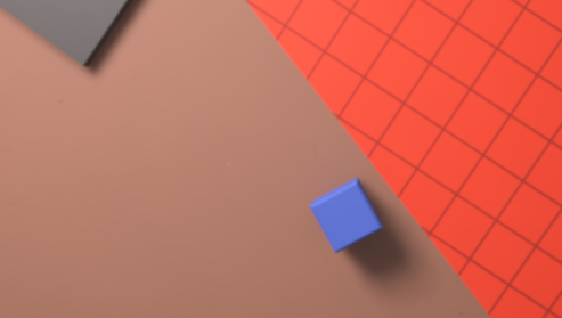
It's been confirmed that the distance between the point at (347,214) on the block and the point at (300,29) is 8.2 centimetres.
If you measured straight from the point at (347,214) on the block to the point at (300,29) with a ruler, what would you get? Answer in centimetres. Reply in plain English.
It's 8.2 centimetres.
